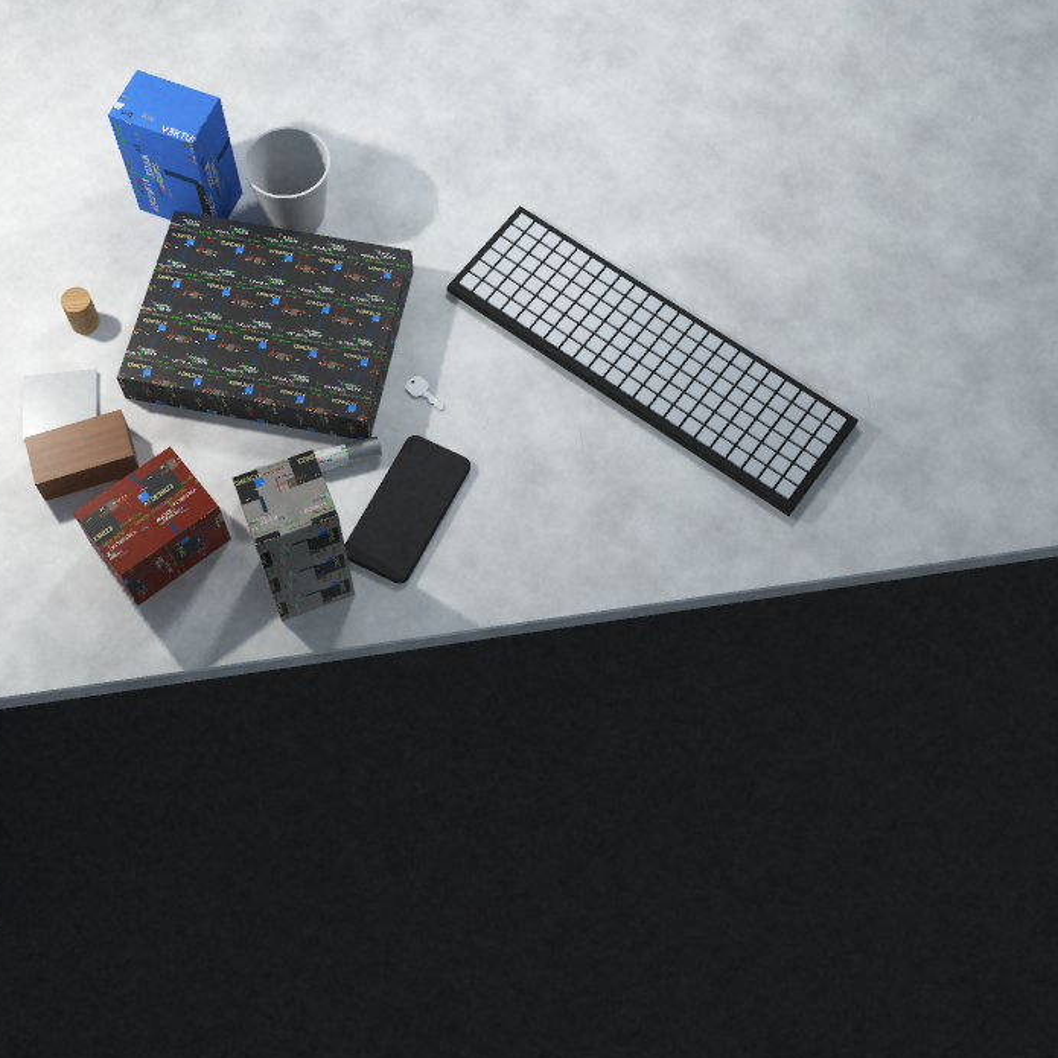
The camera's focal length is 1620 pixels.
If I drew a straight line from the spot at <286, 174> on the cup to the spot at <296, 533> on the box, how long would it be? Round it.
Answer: 52 centimeters
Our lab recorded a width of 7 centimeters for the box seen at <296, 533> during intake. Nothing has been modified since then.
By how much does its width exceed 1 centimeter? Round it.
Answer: 6 centimeters
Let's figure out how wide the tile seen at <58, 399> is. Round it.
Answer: 7 centimeters
